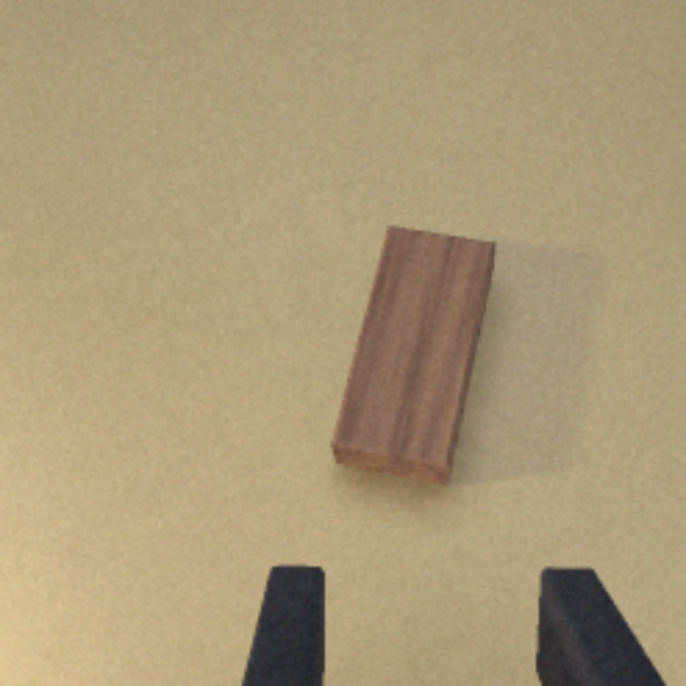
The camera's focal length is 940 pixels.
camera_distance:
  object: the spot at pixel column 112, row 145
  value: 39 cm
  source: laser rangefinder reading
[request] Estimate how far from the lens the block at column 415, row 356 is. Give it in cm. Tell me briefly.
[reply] 31.1 cm.
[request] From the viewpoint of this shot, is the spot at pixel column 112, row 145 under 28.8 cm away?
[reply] no
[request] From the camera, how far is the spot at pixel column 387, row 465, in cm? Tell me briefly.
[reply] The depth is 30.7 cm.
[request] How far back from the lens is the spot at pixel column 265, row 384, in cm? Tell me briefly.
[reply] 33.6 cm.
